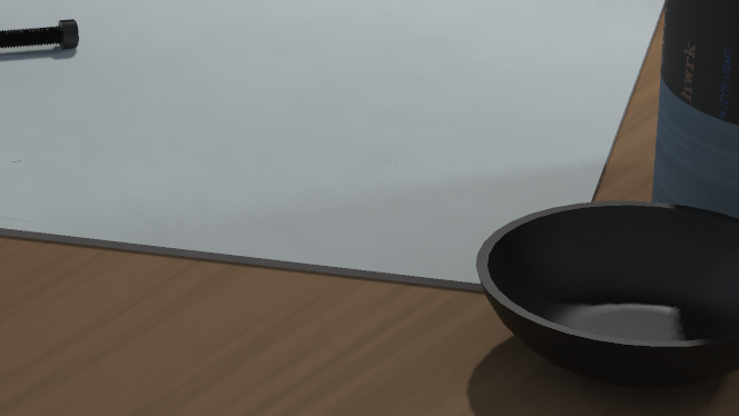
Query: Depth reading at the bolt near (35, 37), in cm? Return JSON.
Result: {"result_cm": 104.3}
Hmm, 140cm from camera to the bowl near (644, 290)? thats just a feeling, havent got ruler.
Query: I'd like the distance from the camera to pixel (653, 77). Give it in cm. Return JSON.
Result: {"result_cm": 104.7}
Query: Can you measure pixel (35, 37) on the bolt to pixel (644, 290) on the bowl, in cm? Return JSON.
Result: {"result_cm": 24.6}
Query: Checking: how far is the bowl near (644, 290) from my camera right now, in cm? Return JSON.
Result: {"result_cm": 89.3}
